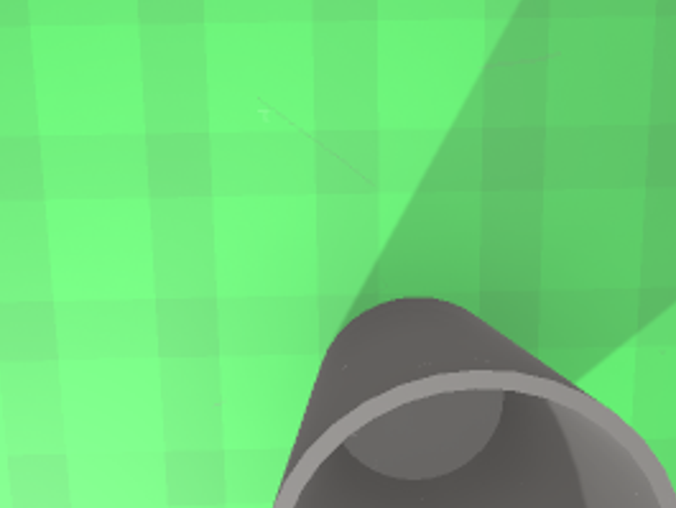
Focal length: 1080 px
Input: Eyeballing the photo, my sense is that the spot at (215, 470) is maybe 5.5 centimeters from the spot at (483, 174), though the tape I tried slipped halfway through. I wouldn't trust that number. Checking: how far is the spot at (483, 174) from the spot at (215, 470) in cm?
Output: 9.8 centimeters
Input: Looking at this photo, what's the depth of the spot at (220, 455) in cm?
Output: 26.5 centimeters
